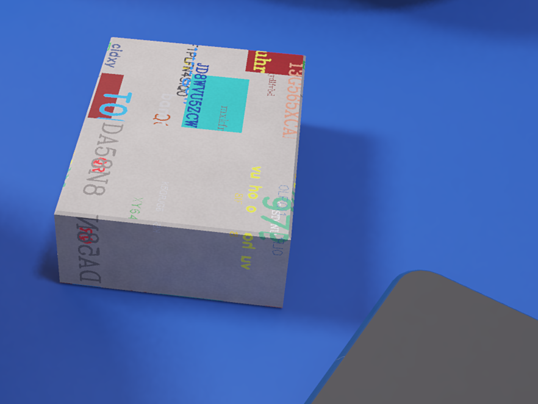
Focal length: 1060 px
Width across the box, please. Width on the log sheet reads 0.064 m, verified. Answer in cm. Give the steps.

Actual span ≈ 6.4 cm (as stated)
There's nothing to calculate: the width is 6.4 cm.
